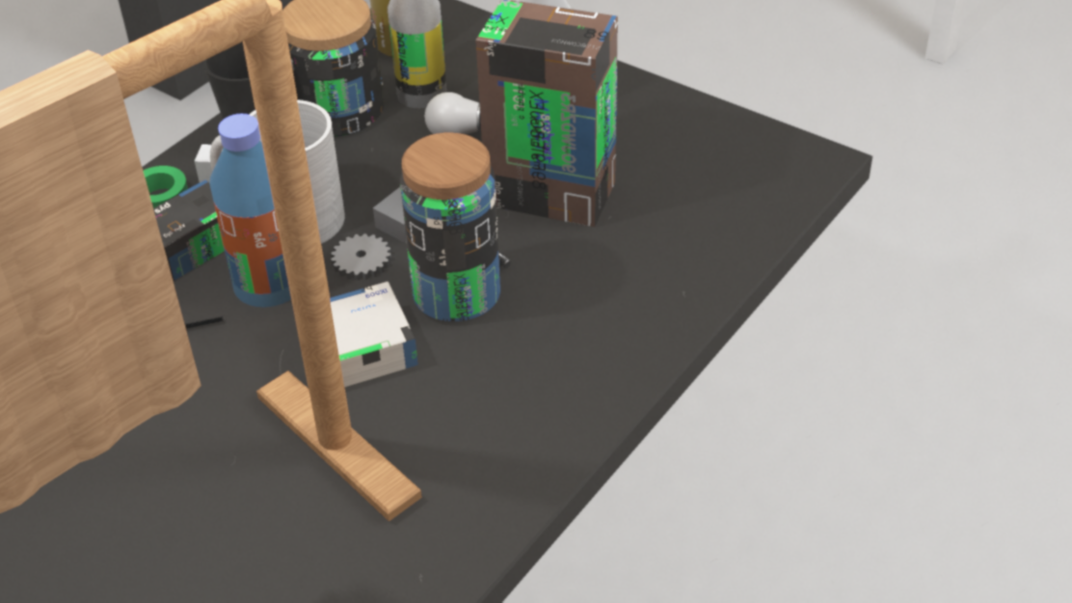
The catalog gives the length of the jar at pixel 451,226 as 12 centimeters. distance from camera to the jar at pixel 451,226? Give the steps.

Actual size = 12.0 cm (your figure)
Edges: (444, 133), (455, 321)
Size in pixels = √((455 - 444)² + (321 - 133)²) = 188 px
Focal length ≈ 1410 px
Depth = focal length × actual size / size in pixels = 1410 × 12.0 / 188 = 90.0 cm
